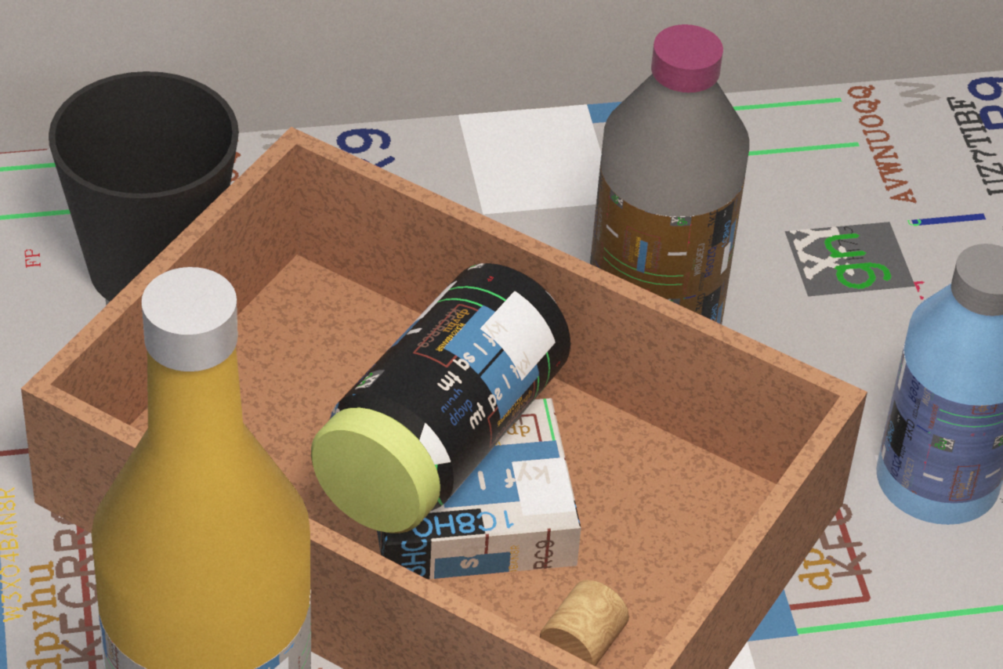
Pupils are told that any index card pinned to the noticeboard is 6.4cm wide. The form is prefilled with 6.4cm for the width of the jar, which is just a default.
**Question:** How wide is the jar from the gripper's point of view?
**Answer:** 6.1cm

